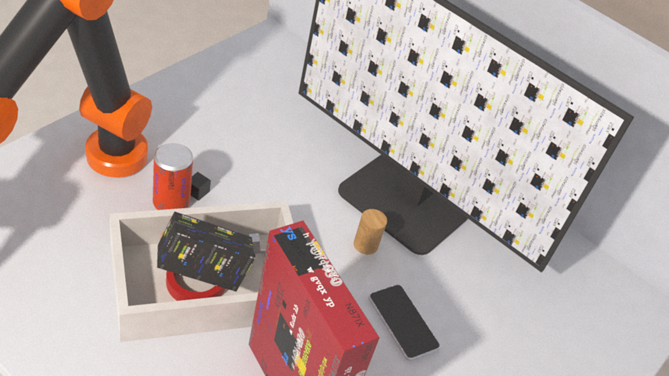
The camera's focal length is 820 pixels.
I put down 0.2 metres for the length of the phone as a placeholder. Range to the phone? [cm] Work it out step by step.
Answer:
Actual size ≈ 13.8 cm
Edge pixels: (383, 288), (425, 355)
Size in pixels = √((425 - 383)² + (355 - 288)²) = 79 px
Depth = focal length · actual size / size in pixels = 820 · 13.8 / 79 = 143.2 cm
